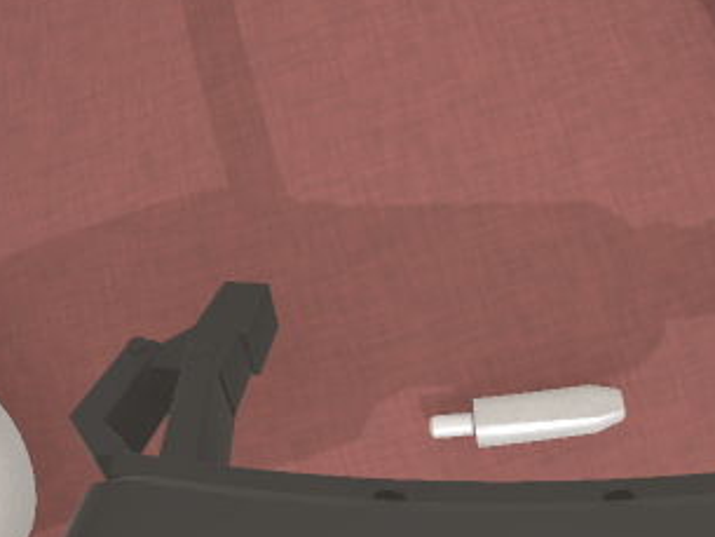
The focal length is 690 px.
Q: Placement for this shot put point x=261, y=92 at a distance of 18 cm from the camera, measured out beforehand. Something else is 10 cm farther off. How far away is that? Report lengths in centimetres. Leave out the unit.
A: 28
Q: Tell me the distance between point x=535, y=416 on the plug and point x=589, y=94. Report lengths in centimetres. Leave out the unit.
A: 8.2
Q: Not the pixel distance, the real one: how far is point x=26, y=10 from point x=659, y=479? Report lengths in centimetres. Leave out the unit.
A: 21.4
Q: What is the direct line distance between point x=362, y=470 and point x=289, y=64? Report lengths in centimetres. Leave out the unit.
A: 10.7
